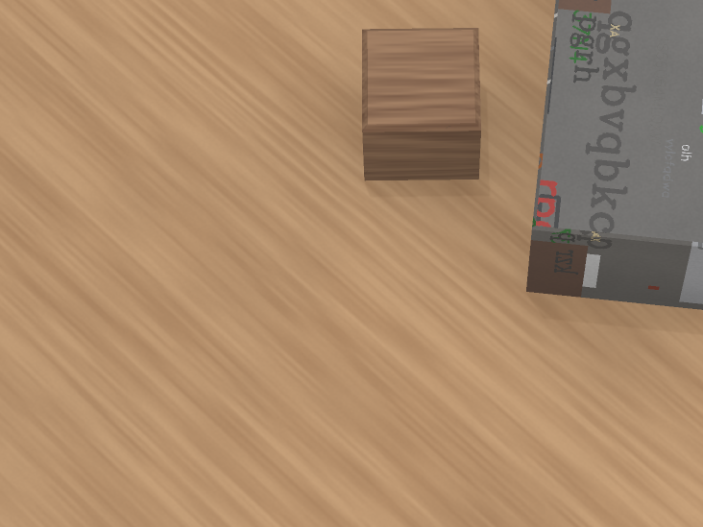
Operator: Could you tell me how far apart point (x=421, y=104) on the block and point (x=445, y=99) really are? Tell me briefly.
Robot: Looks like 0.006 m.
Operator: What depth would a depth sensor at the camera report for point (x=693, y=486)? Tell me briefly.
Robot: 0.609 m from the camera.
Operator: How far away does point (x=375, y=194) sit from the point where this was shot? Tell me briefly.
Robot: Depth: 0.644 m.
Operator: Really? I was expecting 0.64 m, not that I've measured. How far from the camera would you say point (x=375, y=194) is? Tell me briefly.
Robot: 0.644 m, roughly.
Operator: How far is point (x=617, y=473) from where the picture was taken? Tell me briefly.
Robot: 0.611 m, roughly.
